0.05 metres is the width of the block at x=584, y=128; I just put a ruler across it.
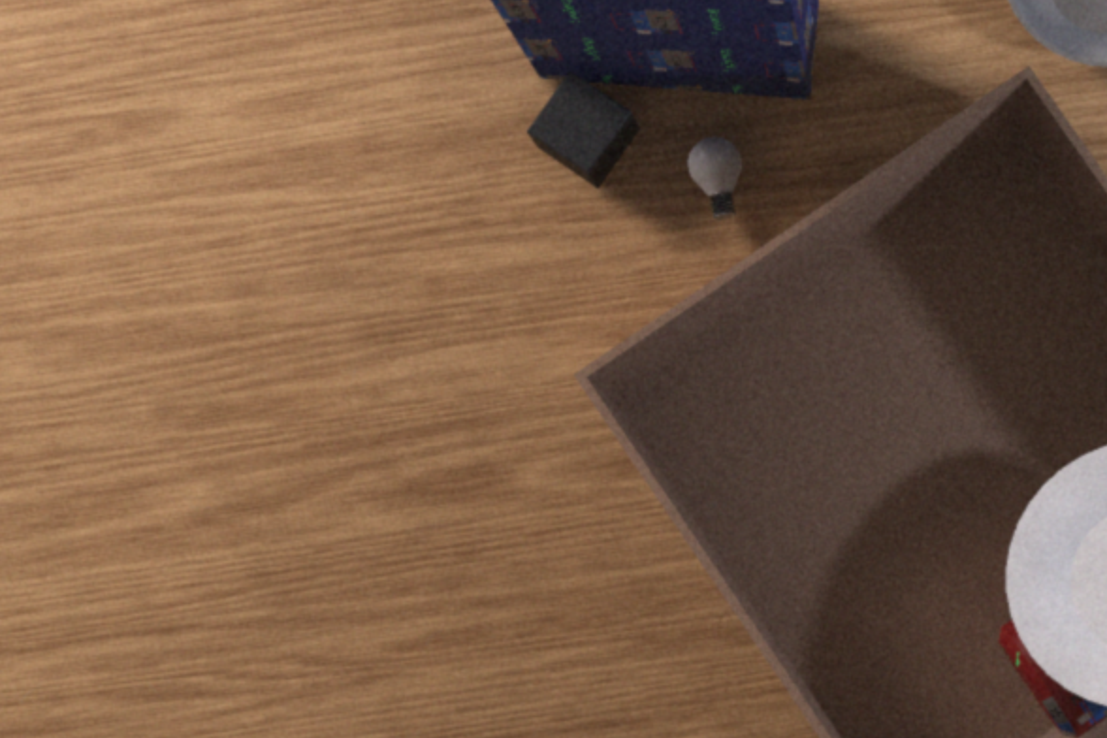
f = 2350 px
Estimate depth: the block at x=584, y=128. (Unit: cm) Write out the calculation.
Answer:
Actual size = 5.0 cm (given)
Edges: (545, 103), (620, 154)
Apparent size = √((620 − 545)² + (154 − 103)²) = 91 px
Depth = focal length × actual size ÷ apparent size = 2350 × 5.0 ÷ 91 = 129.1 cm
